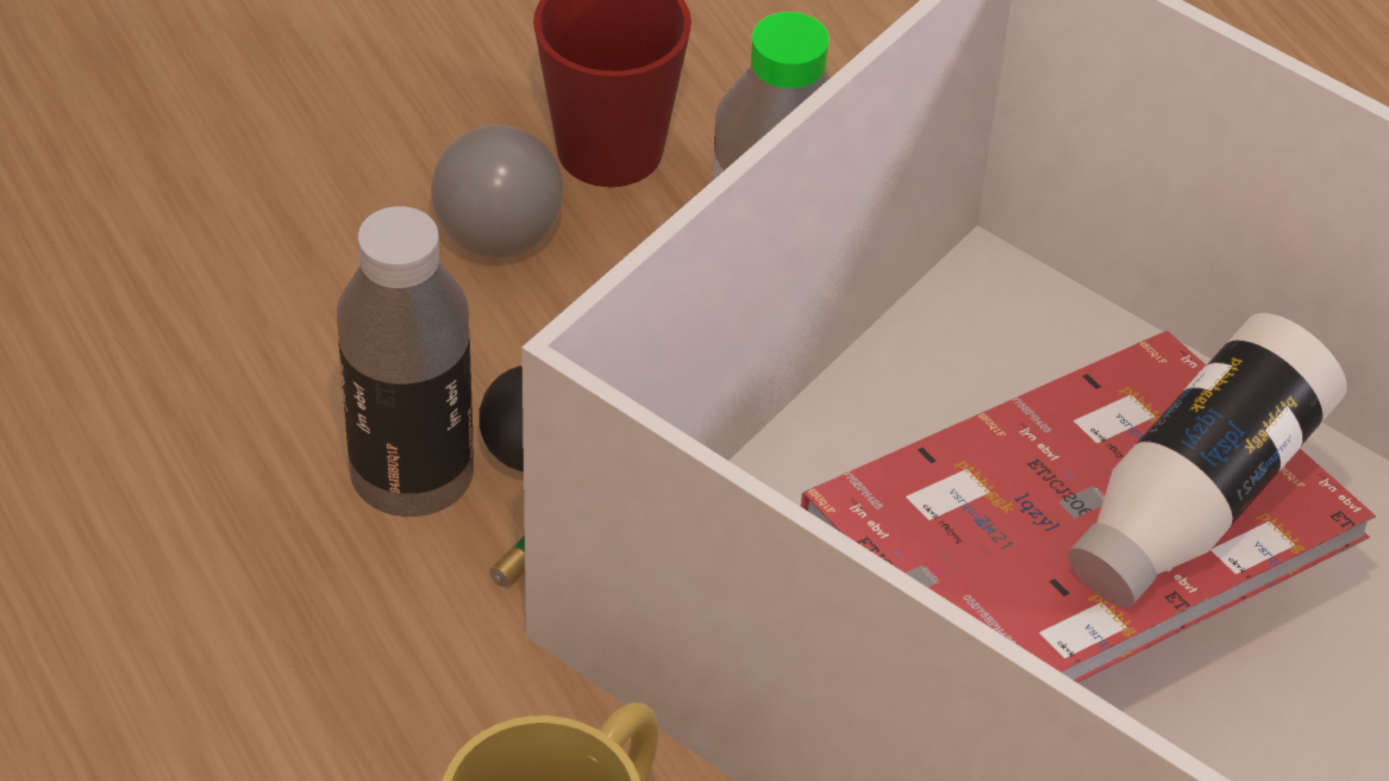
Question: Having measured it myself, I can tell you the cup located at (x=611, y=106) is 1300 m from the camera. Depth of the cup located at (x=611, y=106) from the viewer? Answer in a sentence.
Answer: About 1314 mm, going by the photo. Is 1300 m a typo?

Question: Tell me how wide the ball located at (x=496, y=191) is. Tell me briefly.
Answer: Maybe 55 mm.

